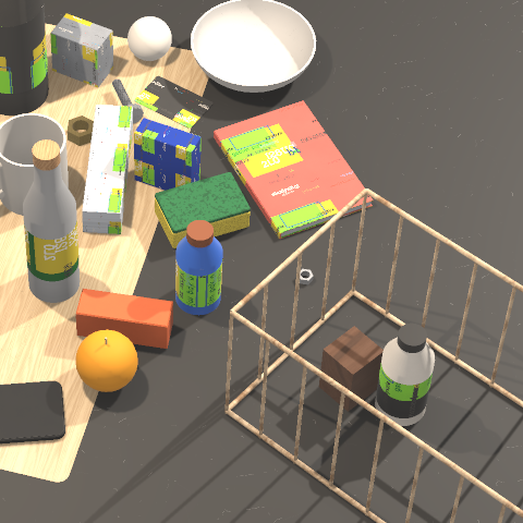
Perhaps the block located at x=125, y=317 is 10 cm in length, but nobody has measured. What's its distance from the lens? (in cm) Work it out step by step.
Real size ≈ 10.9 cm
Opposite edges: (76, 311), (171, 325)
Size in the image = √((171 − 76)² + (325 − 311)²) = 96 px
Focal length ≈ 1930 px
Depth = focal length × real size / size in the image = 1930 × 10.9 / 96 = 219.1 cm
